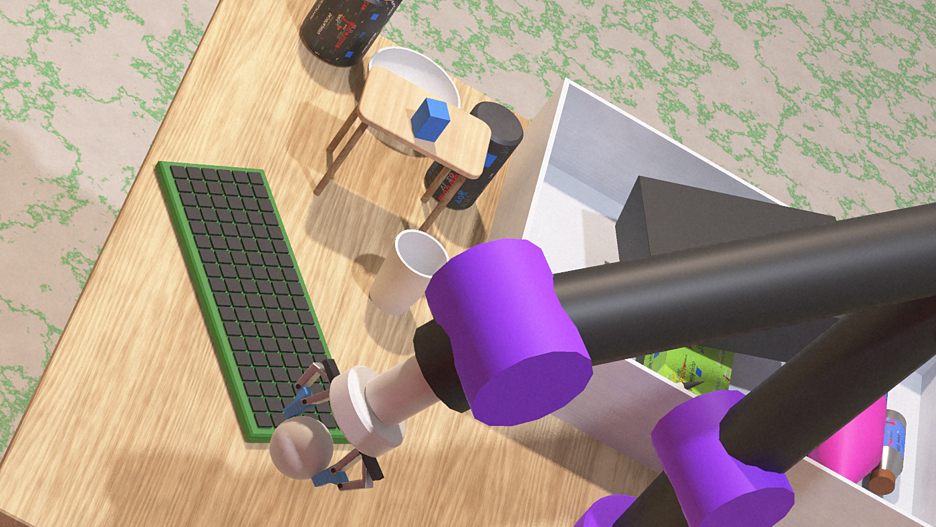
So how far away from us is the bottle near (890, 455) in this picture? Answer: Around 3 m.
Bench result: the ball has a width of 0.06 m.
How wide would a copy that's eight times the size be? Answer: 0.48 m.
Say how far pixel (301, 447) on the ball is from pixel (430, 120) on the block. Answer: Around 0.67 m.
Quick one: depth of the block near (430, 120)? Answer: Around 2.99 m.
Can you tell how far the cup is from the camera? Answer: Around 2.96 m.
